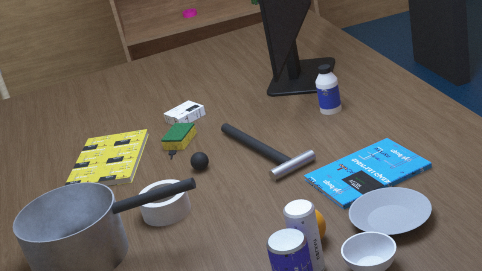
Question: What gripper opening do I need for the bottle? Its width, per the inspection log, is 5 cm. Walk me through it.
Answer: Real size ≈ 5.0 cm (your figure)
So the width is 5.0 cm.
